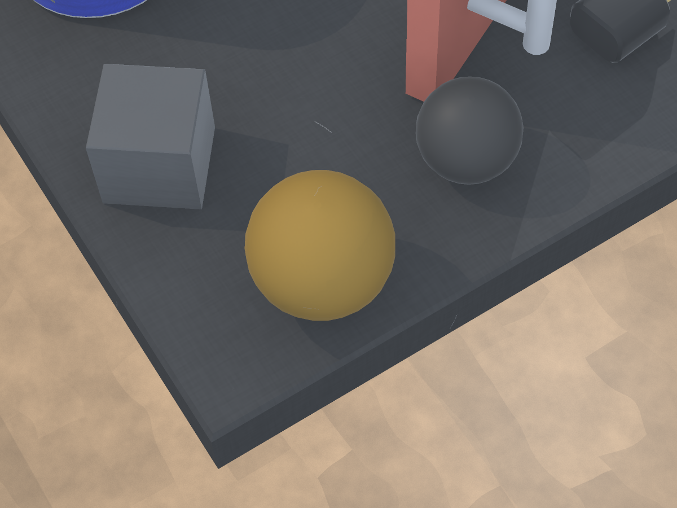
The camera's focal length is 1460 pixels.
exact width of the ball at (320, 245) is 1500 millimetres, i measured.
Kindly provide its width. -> Roughly 55 millimetres. The 1500 millimetres figure must have the wrong number or unit.
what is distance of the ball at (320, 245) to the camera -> approximately 523 millimetres
